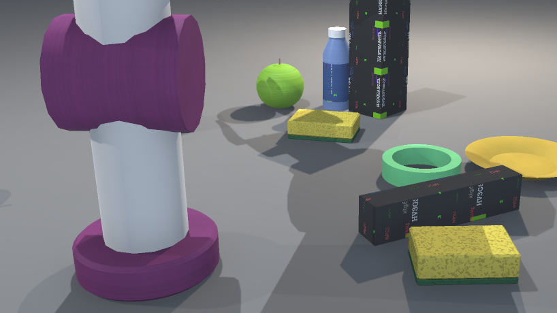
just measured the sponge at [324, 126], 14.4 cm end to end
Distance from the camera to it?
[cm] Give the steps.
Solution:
Real span ~ 14.4 cm (from the question)
Endpoints: (287, 123), (359, 128)
Span in the image = sqrt((359 - 287)**2 + (128 - 123)**2) = 72 px
Focal length ~ 670 px
Depth = focal length * real span / span in the image = 670 * 14.4 / 72 = 134.0 cm
